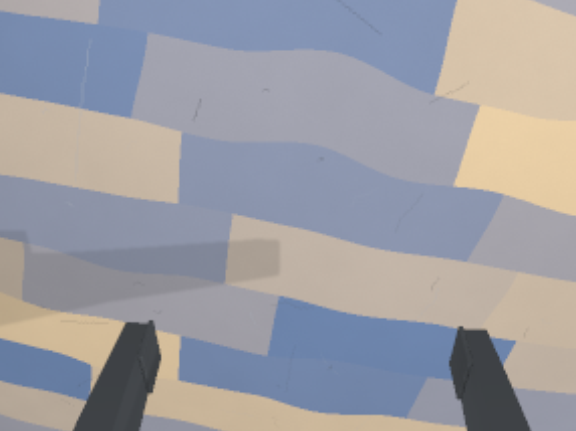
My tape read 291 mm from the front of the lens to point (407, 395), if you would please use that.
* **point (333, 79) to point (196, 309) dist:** 127 mm
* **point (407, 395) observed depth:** 291 mm
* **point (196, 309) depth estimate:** 265 mm
